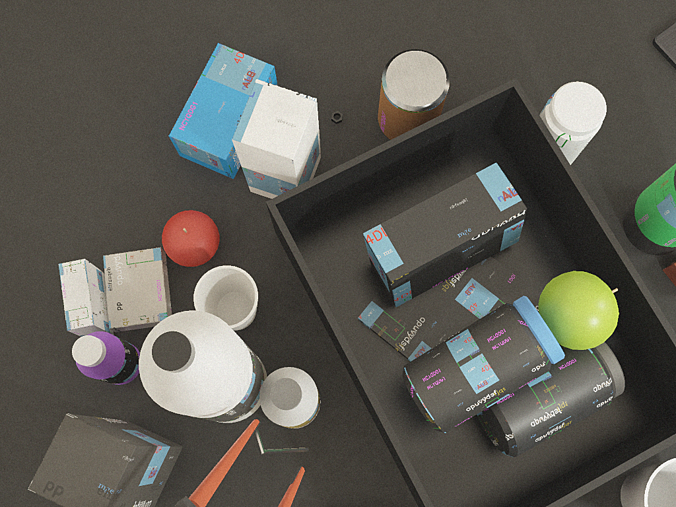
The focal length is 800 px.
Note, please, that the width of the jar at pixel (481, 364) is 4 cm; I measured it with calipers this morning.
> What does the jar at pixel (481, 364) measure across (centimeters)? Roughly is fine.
4 cm
